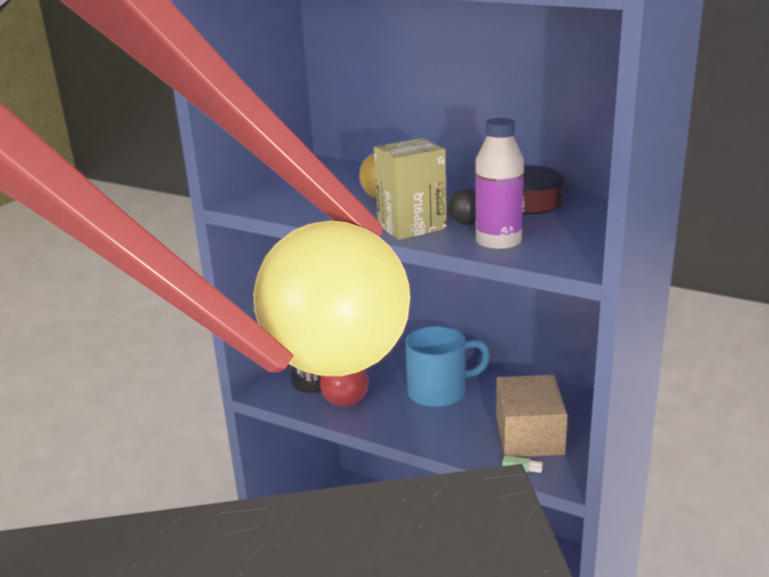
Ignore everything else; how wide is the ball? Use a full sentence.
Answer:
The ball measures 1.5 inches across.
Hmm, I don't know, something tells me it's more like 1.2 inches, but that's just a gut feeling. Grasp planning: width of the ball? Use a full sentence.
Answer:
Measured across, the ball comes to 1.5 inches.
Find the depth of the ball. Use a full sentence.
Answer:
The distance between the lens and the ball is 8.9 inches.
